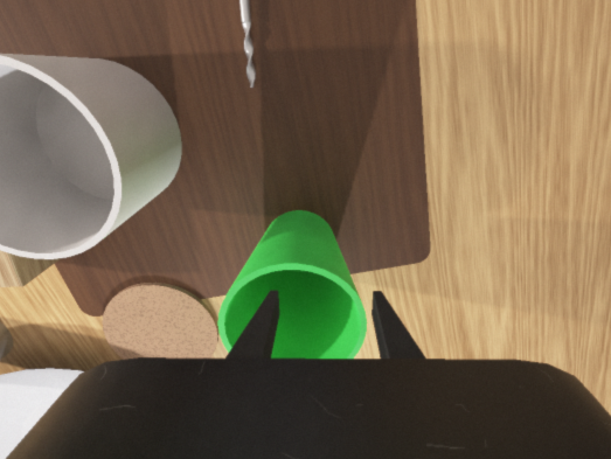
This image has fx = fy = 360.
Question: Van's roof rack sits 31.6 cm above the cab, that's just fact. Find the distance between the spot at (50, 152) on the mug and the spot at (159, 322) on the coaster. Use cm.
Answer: ~13.7 cm

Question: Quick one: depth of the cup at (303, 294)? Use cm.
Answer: ~24 cm

